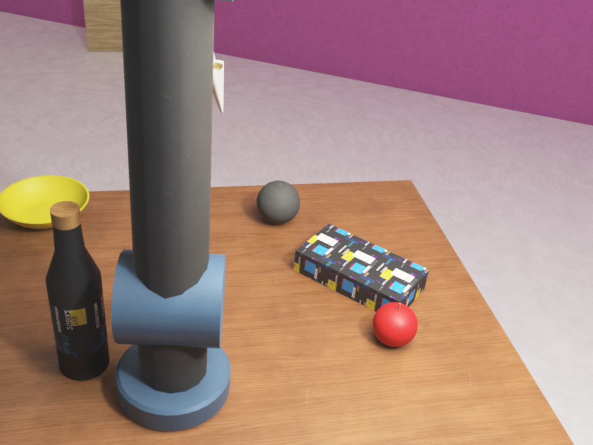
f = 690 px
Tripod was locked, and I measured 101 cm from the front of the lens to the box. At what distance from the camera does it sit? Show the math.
Depth = 101.0 cm, as given
No estimate is needed, so the answer is 101.0 cm.
